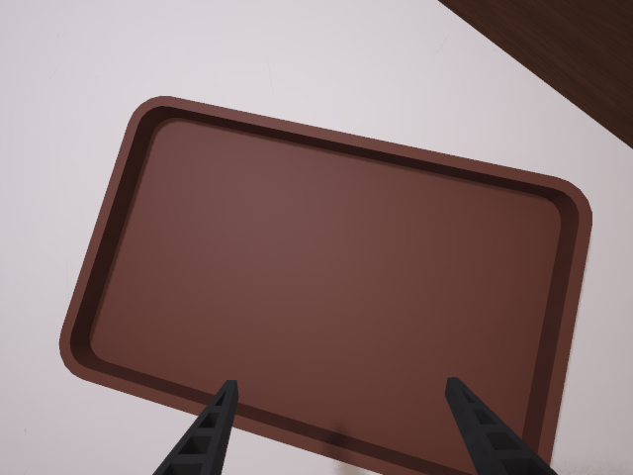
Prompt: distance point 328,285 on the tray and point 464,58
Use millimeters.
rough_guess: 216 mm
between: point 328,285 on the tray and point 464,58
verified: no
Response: ~186 mm

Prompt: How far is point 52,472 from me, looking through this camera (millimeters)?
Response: ~227 mm

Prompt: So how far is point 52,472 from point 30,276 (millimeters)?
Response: ~135 mm

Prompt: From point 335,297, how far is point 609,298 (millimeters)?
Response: ~173 mm

